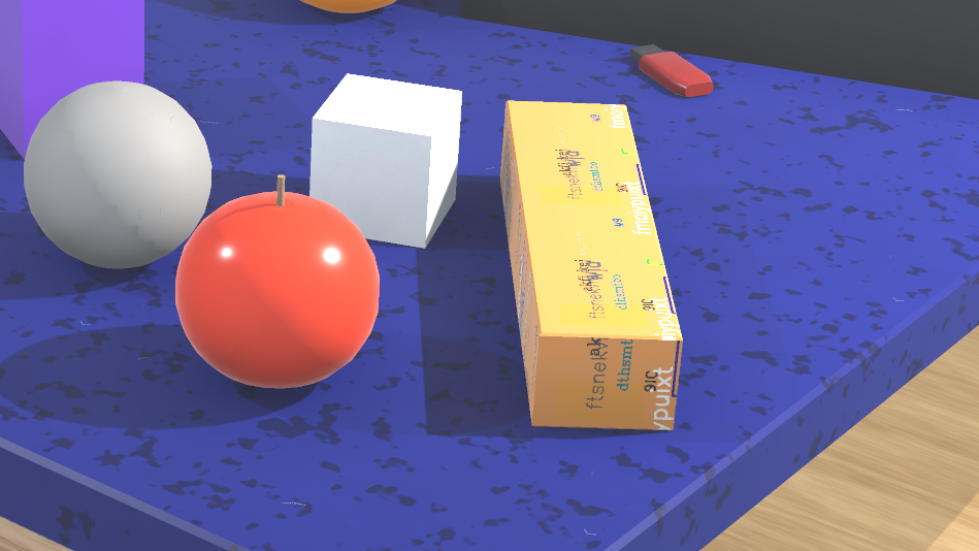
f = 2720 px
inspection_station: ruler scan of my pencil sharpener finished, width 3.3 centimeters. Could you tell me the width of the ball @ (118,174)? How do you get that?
Depth ≈ 95.3 cm
Edges: (24, 175), (210, 175)
Size in the image = 210 - 24 = 186 px
Real size = depth * size in the image / focal length = 95.3 * 186 / 2720 = 6.5 cm
